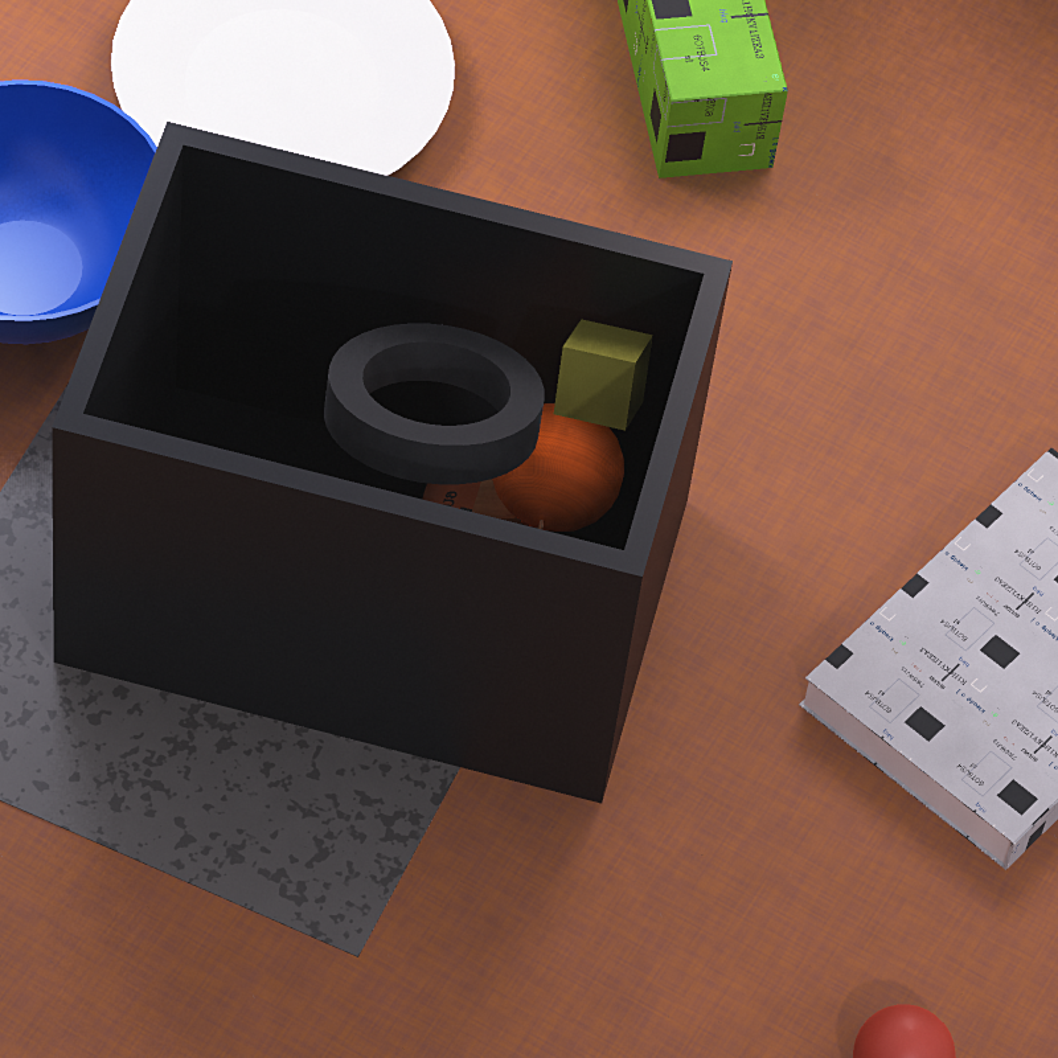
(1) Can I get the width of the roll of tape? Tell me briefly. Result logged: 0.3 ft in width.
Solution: 0.3 ft
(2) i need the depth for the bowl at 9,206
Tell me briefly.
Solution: The depth is 7.5 ft.
